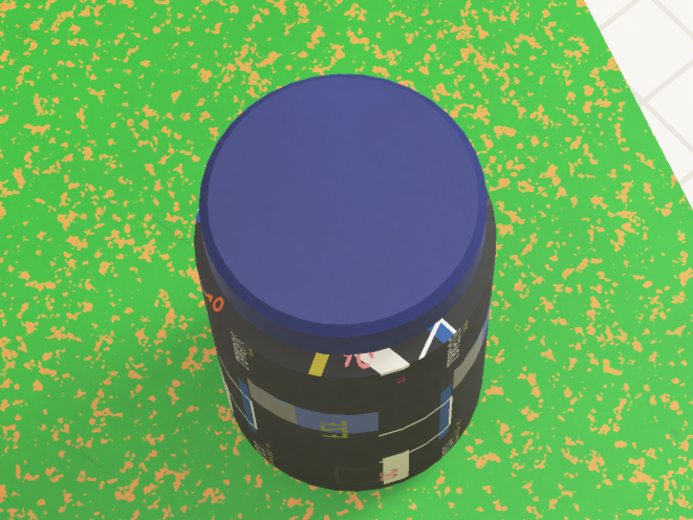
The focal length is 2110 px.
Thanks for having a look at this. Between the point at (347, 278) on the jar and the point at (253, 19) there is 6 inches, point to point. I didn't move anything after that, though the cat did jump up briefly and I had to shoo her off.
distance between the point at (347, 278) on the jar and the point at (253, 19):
6 inches
